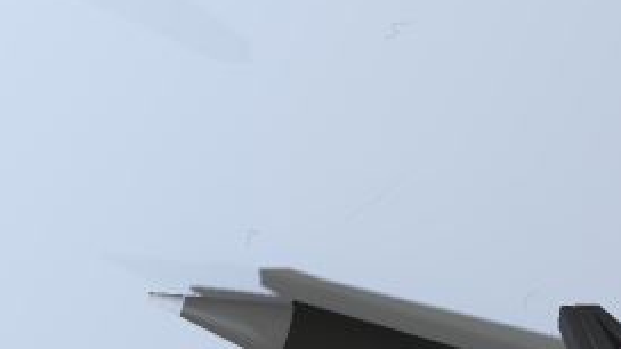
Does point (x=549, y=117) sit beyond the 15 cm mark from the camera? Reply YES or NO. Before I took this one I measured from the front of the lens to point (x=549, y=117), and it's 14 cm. NO.
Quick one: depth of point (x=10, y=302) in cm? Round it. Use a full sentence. The z-distance from the camera to point (x=10, y=302) is 16 cm.
